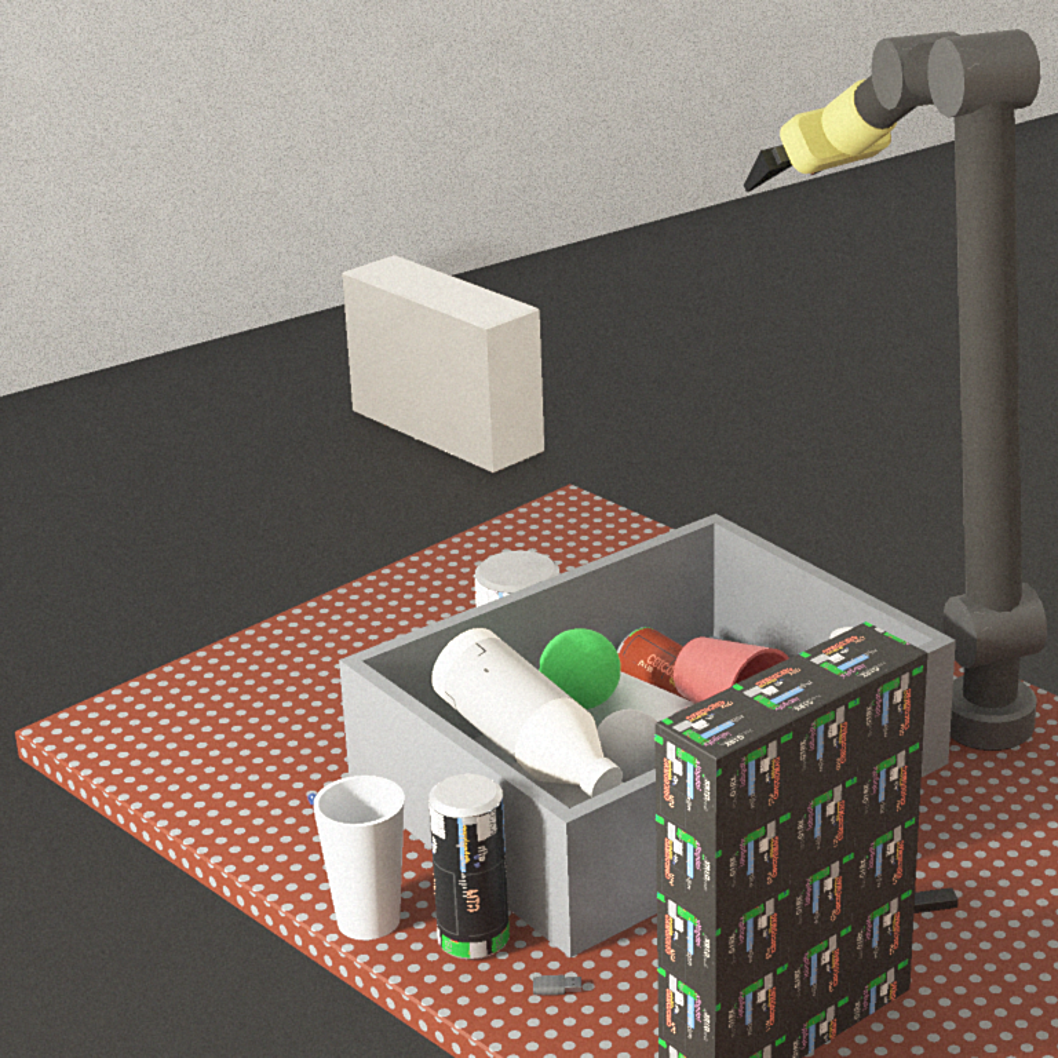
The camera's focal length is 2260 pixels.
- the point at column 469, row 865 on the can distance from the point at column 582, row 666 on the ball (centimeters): 25
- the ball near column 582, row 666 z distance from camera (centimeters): 182
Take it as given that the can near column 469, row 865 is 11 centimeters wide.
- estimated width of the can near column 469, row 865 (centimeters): 11
